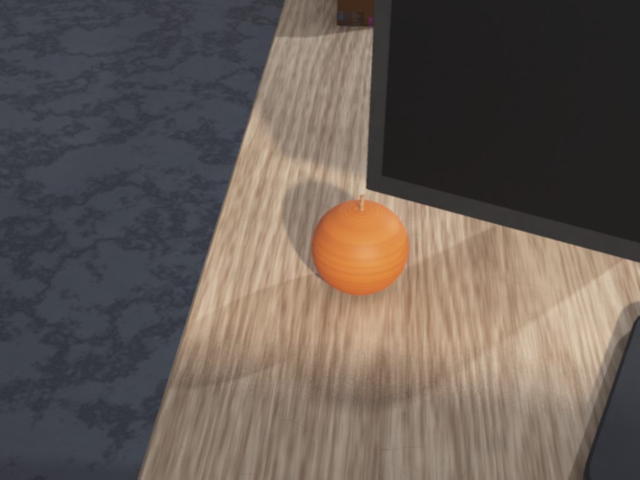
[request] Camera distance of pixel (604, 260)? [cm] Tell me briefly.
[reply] 60.9 cm, roughly.
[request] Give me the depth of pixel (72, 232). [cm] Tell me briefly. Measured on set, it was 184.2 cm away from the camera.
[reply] The camera is 184.2 cm from pixel (72, 232).
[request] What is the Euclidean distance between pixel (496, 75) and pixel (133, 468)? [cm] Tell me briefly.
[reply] It comes to 108.9 cm.
